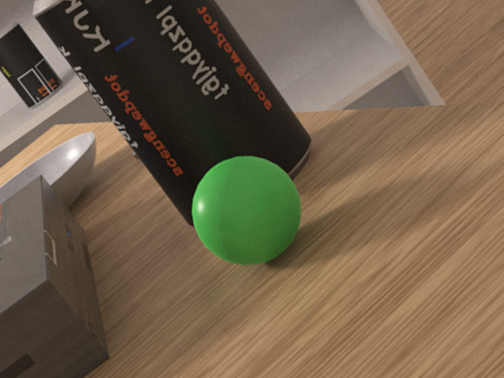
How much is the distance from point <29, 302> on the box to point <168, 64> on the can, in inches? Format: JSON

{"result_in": 4.3}

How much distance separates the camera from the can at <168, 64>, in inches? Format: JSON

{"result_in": 18.4}

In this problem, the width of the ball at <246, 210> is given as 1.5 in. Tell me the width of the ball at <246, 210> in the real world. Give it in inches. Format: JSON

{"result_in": 1.5}

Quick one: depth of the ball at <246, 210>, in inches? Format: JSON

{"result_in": 15.7}

